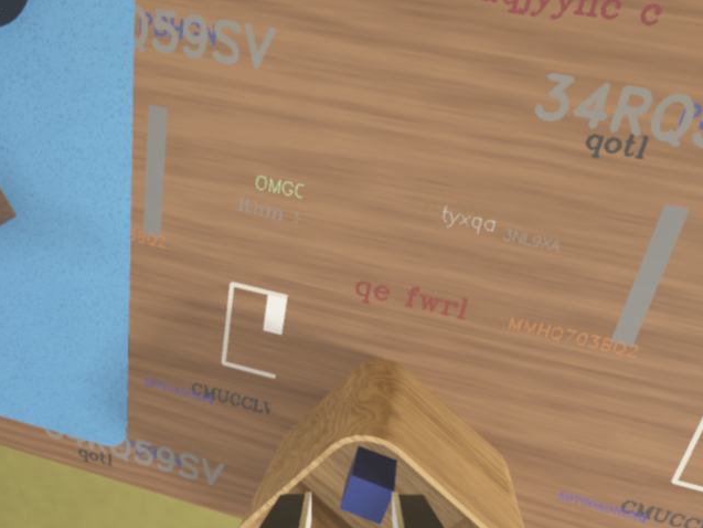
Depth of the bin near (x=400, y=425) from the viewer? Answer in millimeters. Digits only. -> 168
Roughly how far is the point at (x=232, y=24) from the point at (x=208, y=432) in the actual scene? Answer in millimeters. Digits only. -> 216
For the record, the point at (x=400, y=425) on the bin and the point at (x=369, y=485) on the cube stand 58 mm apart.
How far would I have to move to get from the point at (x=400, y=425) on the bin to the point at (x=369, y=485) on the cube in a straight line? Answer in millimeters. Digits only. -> 58
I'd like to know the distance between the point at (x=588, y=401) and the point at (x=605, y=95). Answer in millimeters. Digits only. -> 138
